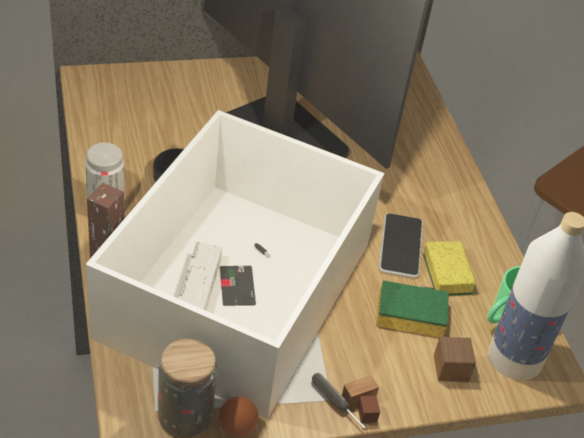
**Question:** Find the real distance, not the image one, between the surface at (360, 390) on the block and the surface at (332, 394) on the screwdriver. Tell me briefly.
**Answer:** I'd say 0.04 metres.

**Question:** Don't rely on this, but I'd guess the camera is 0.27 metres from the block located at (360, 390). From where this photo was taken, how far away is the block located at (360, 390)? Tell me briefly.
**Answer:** 1.48 metres from the camera.

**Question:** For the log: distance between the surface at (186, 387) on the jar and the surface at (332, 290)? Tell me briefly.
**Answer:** roughly 0.33 metres

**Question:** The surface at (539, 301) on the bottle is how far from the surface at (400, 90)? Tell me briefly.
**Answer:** Roughly 0.39 metres in a straight line.

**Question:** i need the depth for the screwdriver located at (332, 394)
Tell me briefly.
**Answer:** Approximately 1.48 metres.

